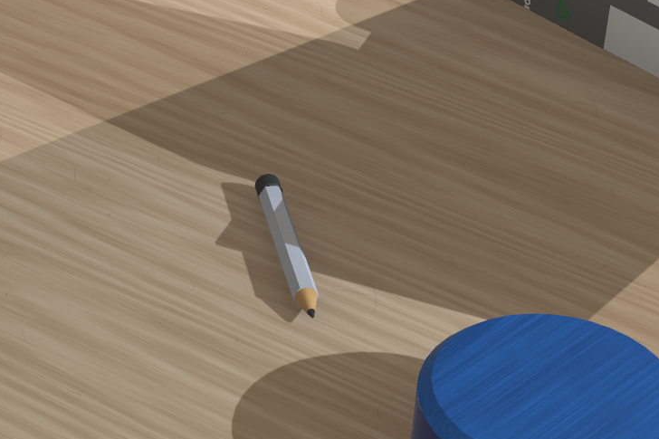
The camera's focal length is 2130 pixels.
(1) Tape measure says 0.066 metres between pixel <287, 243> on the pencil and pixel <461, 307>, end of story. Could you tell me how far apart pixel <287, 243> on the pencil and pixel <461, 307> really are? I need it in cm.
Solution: I'll go with the given 6.6 centimeters.
